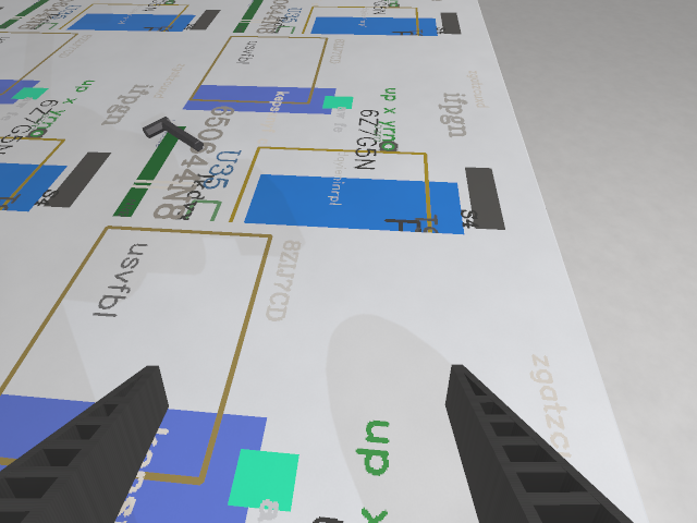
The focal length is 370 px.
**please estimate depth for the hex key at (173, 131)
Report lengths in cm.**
30.6 centimetres

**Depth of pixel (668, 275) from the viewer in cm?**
118 centimetres

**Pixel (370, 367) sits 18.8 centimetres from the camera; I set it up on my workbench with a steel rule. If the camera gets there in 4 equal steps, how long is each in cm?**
4.7 centimetres

